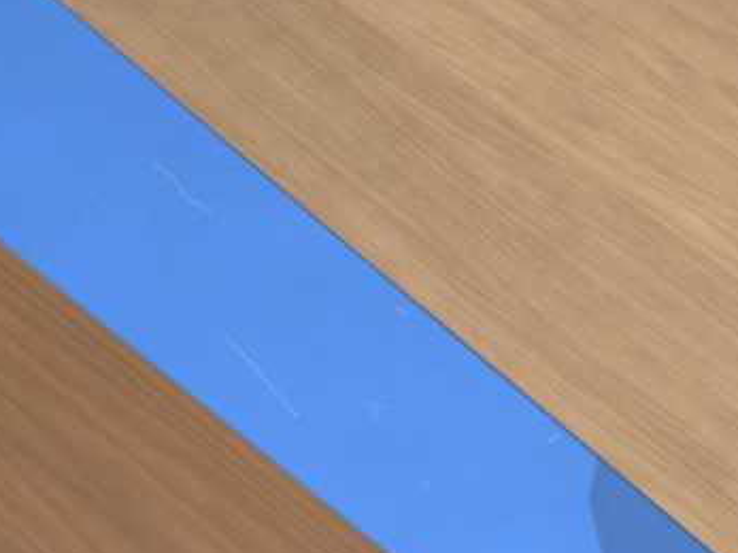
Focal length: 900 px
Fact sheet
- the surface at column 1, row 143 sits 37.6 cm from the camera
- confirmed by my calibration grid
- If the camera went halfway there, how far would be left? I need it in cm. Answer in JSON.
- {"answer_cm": 18.8}
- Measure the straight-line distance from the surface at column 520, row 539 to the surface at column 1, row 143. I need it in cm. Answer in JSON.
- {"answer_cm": 25.8}
